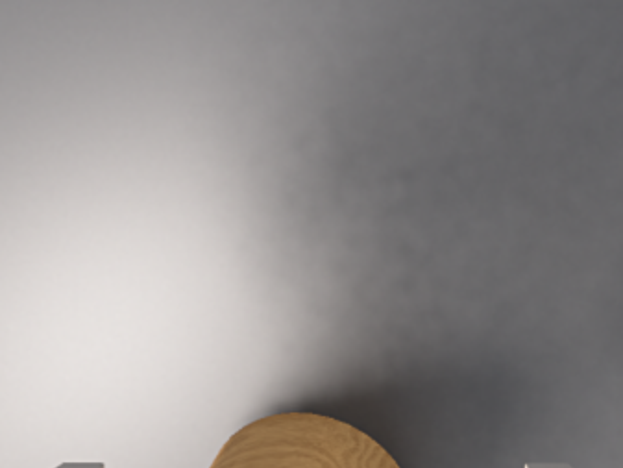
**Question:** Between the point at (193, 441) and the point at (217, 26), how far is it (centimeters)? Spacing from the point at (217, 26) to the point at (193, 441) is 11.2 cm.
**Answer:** 11.2 cm

